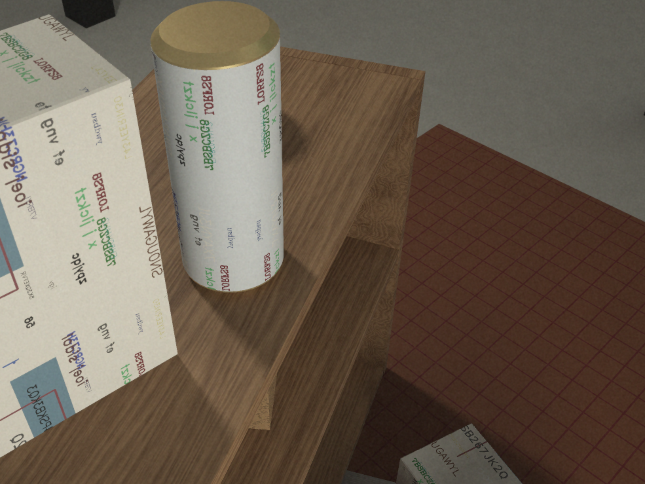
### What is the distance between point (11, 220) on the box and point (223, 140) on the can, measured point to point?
Around 96 mm.

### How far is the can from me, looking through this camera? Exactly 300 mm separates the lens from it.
300 mm.

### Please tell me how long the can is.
Around 137 mm.

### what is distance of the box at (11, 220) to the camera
Around 244 mm.

